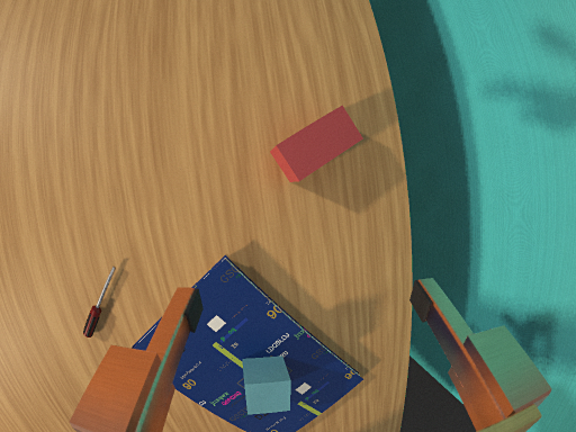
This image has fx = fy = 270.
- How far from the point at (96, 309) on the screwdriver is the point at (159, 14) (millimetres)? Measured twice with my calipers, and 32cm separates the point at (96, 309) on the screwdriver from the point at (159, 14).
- 320 mm
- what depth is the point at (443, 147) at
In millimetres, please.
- approx. 570 mm
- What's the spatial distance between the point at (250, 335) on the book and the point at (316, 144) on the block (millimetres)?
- approx. 192 mm
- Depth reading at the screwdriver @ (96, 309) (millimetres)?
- approx. 226 mm
